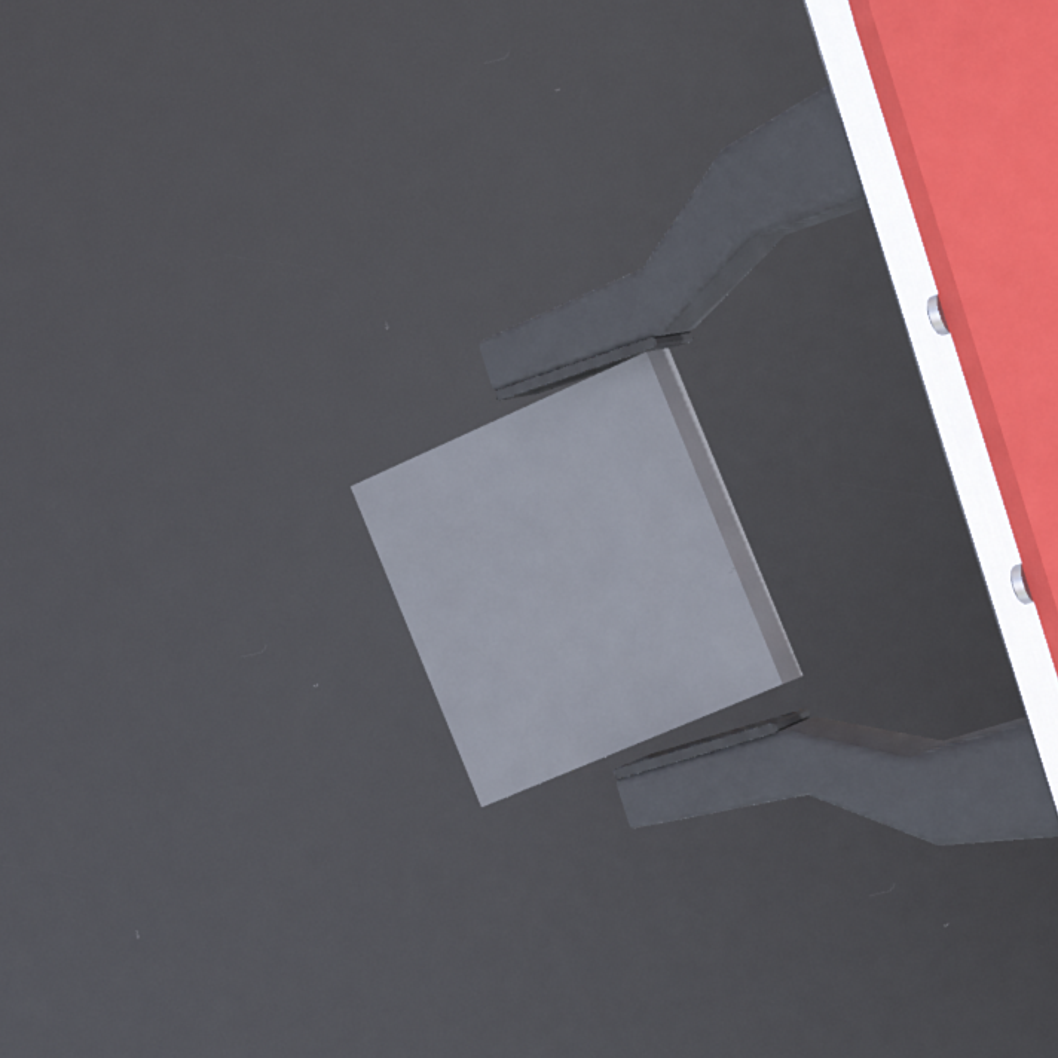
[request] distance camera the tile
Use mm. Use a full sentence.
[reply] The tile has a depth from the camera of 527 mm.
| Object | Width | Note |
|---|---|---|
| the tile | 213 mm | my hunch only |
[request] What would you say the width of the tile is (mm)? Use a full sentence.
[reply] Measured across, the tile comes to 47 mm.
